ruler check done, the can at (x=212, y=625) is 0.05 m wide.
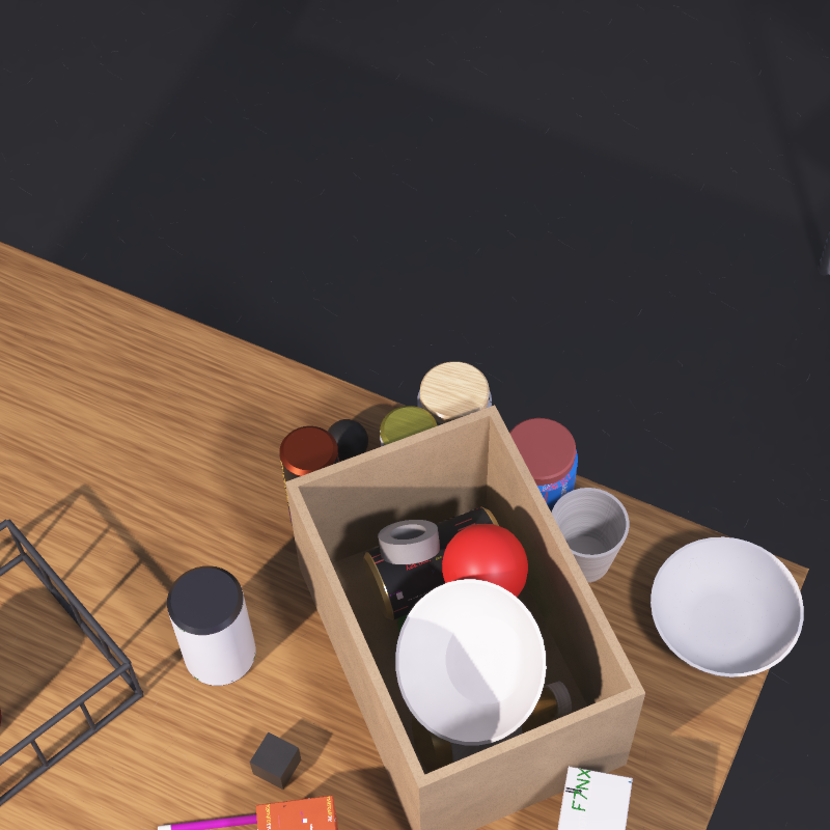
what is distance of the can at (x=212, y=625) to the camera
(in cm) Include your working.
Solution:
Actual size = 5.0 cm (your figure)
Edge pixels: (176, 637), (247, 614)
Size in pixels = √((247 - 176)² + (637 - 614)²) = 75 px
Focal length ≈ 1670 px
Depth = focal length × actual size / size in pixels = 1670 × 5.0 / 75 = 111.3 cm
